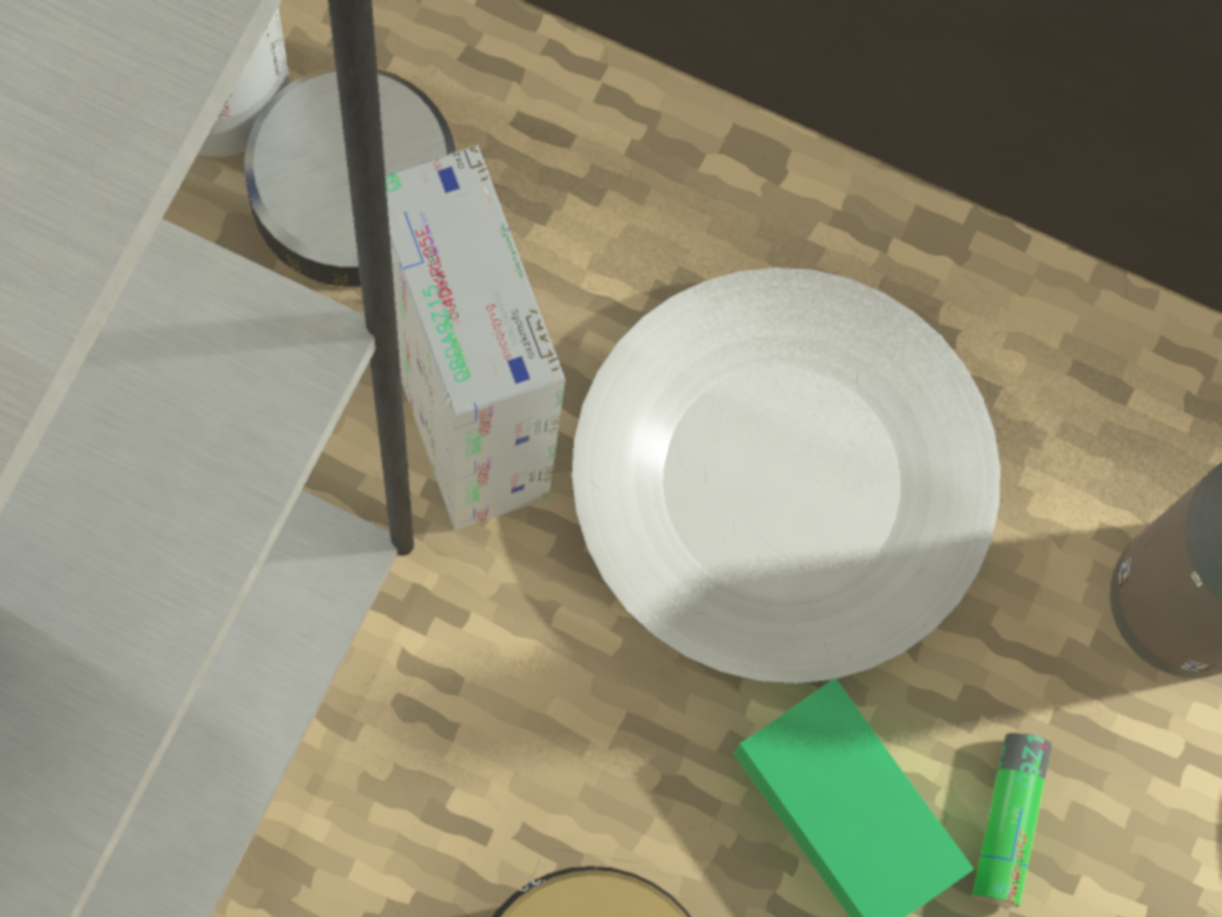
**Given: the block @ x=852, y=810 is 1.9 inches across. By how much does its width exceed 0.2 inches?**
1.7 inches.

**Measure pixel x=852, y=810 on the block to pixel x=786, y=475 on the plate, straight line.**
5.5 inches.

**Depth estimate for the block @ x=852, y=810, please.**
38.5 inches.

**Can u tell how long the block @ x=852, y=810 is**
3.4 inches.

